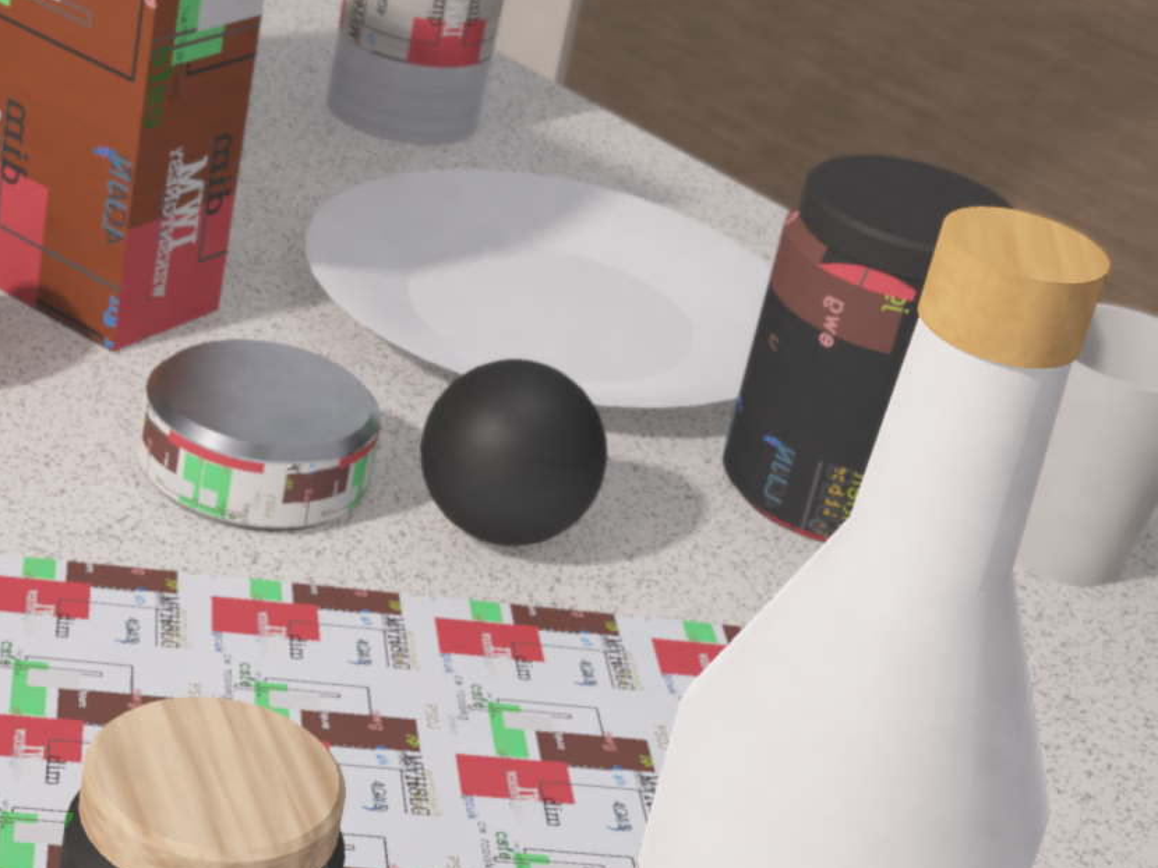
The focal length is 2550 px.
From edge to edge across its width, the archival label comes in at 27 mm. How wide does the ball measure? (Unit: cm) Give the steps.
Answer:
Distance from the camera ≈ 89.3 cm
Edge pixels: (436, 504), (590, 401)
Size in pixels = sqrt((590 - 436)^2 + (504 - 401)^2) = 185 px
Actual size = distance from the camera * size in pixels / focal length = 89.3 * 185 / 2550 = 6.5 cm
